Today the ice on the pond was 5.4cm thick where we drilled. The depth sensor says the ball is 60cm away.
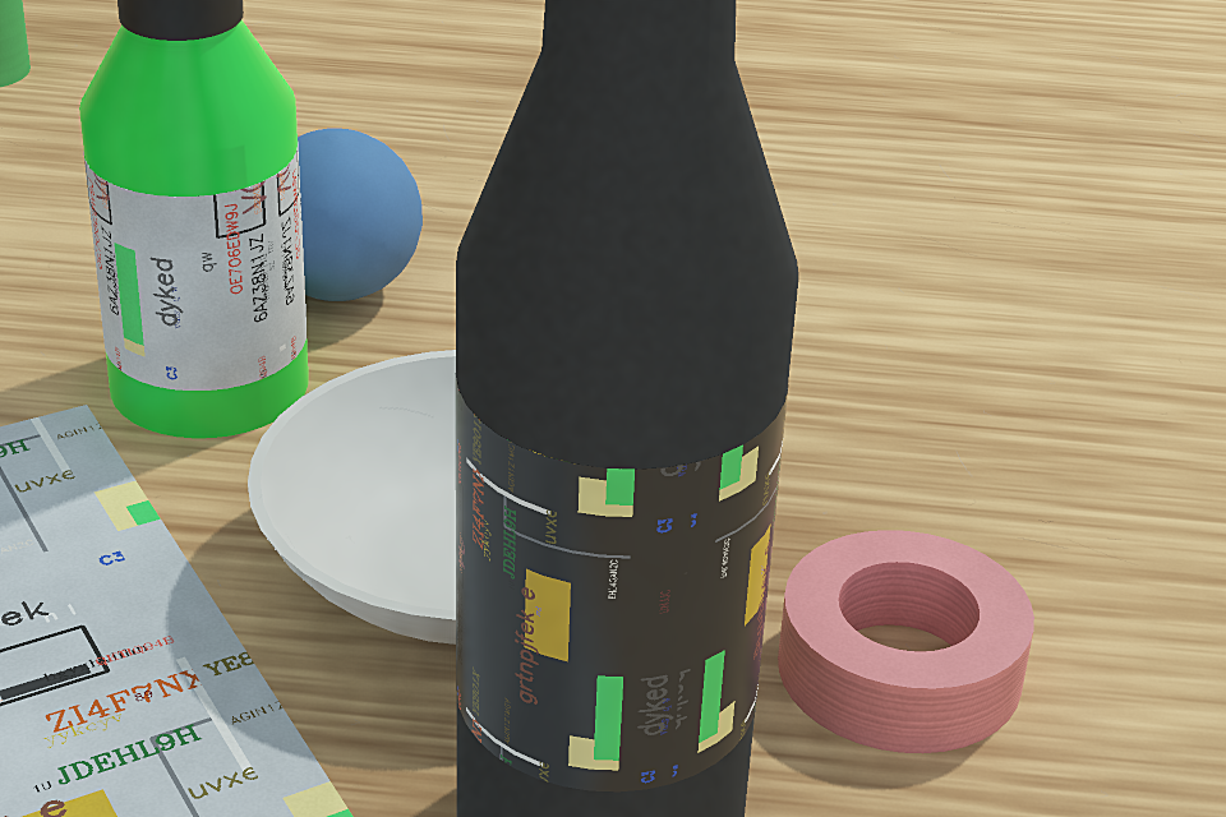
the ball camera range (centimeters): 60
